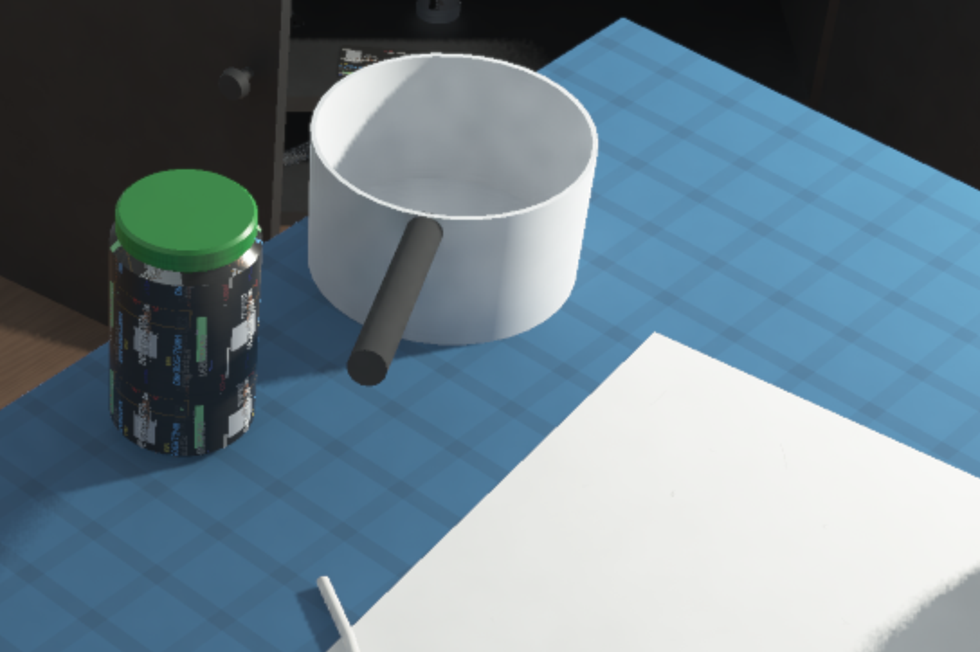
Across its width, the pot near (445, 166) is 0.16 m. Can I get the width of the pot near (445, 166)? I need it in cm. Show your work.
Actual size = 16.0 cm (from the question)
No estimate is needed, so the answer is 16.0 cm.
